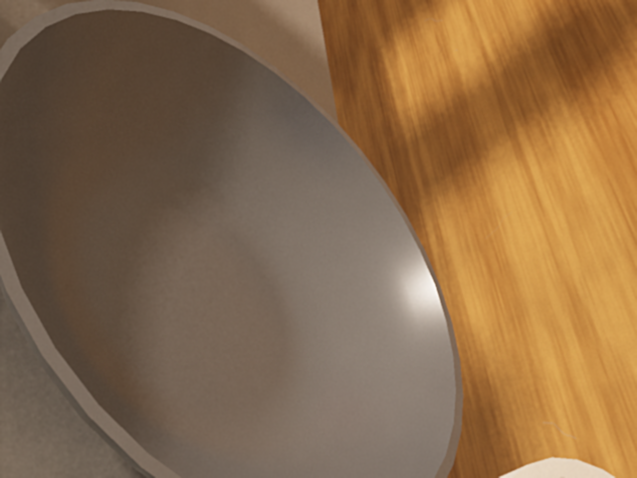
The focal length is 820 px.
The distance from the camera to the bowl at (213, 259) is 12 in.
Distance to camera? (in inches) 12 in
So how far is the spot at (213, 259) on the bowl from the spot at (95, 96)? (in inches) about 2.8 in
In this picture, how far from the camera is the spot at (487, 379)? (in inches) about 26.4 in
